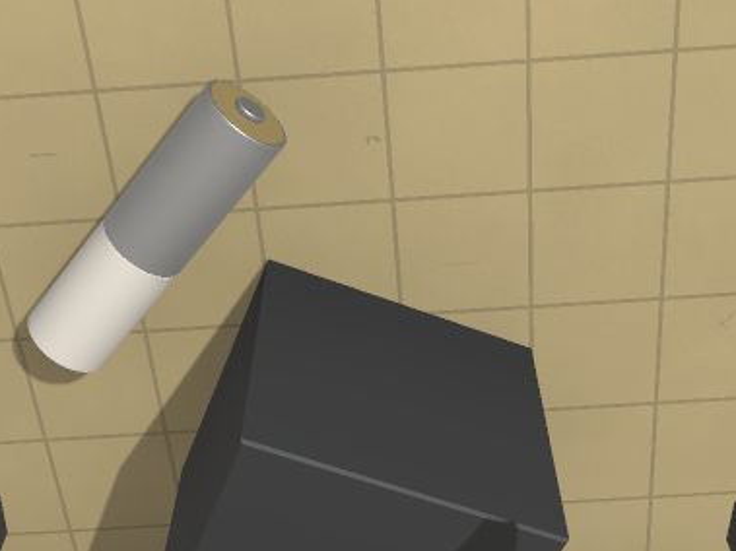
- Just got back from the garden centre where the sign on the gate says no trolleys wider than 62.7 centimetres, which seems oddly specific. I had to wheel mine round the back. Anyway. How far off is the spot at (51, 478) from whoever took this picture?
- Approx. 28.2 centimetres.
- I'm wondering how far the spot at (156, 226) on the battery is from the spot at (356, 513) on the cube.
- Approx. 6.6 centimetres.
